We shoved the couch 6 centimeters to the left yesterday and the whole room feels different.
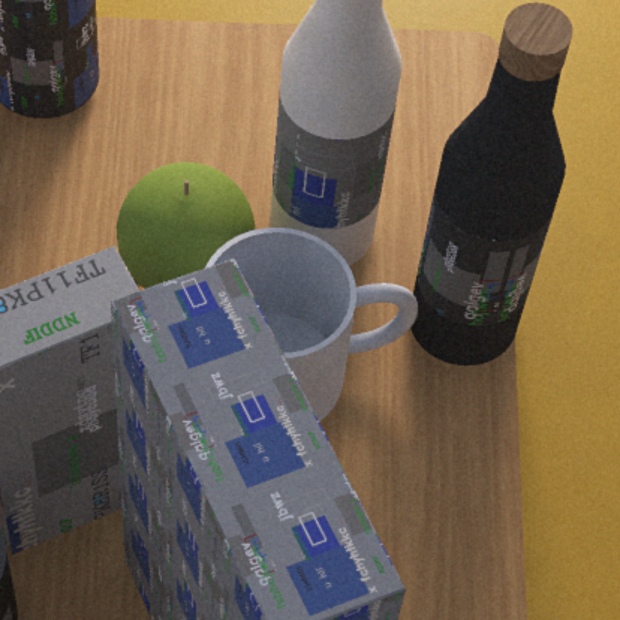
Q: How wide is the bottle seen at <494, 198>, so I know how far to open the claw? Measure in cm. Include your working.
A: Distance from the camera ≈ 87.0 cm
Opposite edges: (441, 166), (556, 201)
Size in pixels = √((556 - 441)² + (201 - 166)²) = 120 px
Focal length ≈ 1810 px
True size = distance from the camera × size in pixels / focal length = 87.0 × 120 / 1810 = 5.8 cm
